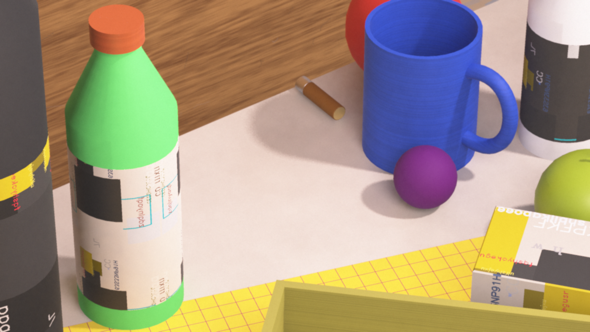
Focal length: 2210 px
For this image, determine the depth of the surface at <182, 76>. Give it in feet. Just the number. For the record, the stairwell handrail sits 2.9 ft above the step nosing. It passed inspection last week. 5.8
